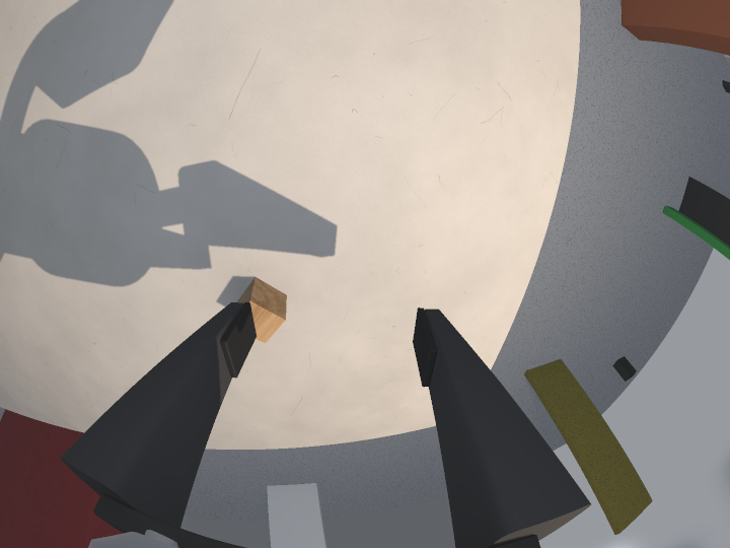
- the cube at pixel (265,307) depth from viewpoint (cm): 13.9
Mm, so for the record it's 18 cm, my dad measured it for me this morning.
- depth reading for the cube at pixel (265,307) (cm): 18
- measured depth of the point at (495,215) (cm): 20.6
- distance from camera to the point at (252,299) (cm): 17.6
